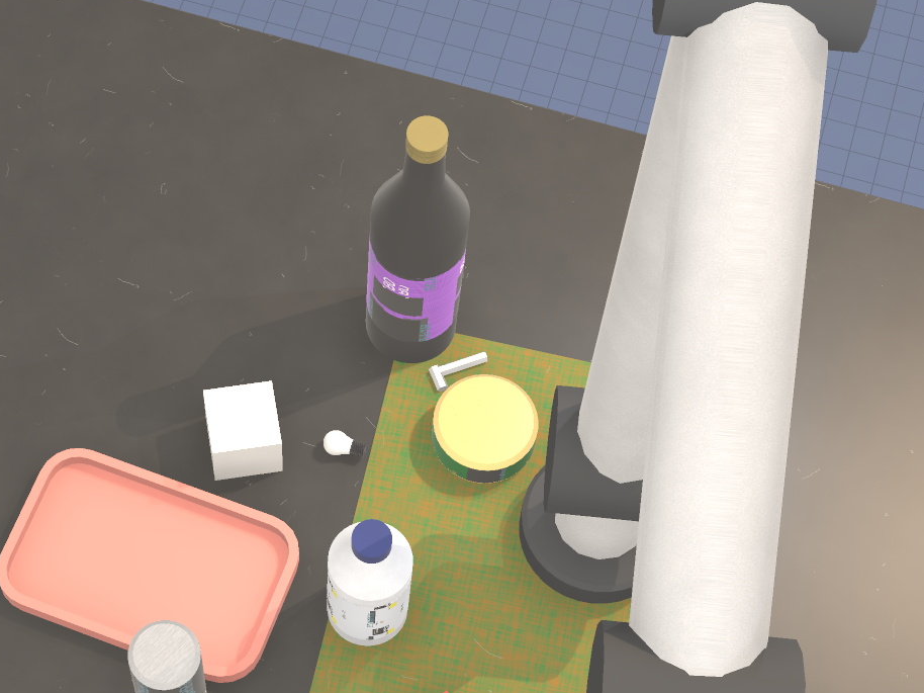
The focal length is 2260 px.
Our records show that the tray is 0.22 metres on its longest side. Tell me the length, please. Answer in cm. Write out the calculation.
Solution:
Real size ≈ 22.0 cm (your figure)
No estimate is needed, so the answer is 22.0 cm.
